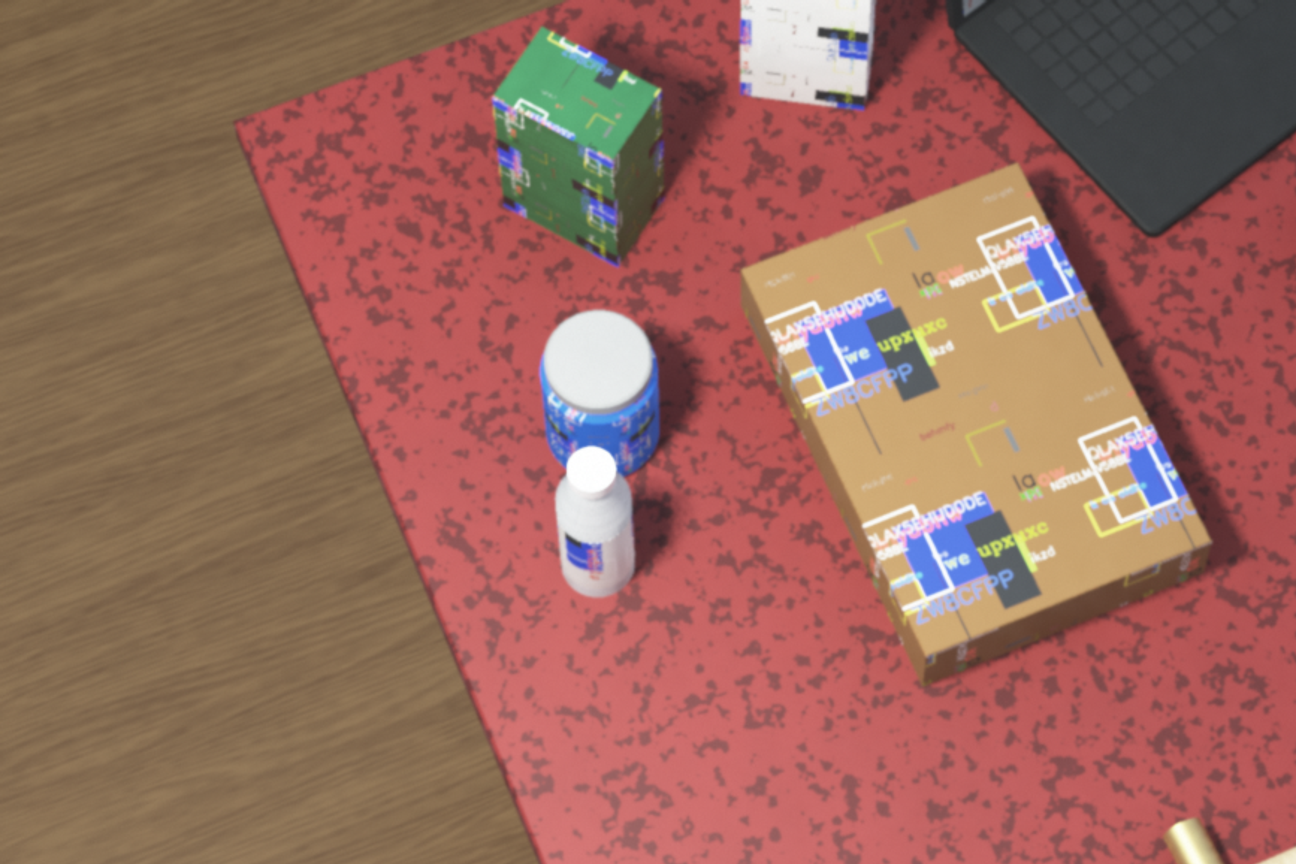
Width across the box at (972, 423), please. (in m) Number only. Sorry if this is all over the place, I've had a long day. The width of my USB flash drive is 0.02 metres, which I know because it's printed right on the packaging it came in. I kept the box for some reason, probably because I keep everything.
0.21
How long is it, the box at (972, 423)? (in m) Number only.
0.31
